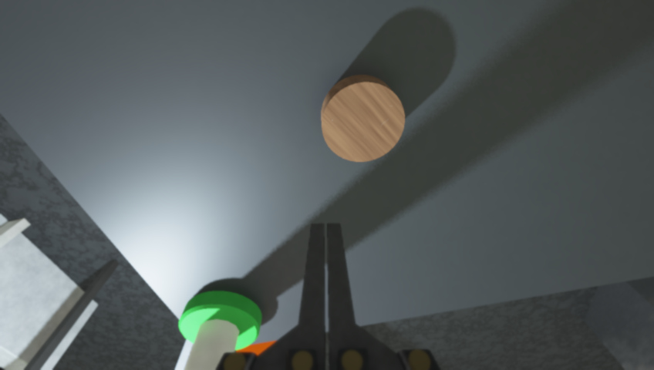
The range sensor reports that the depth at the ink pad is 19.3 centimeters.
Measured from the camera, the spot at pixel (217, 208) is 26.4 centimeters away.
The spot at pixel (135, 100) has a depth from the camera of 21.1 centimeters.
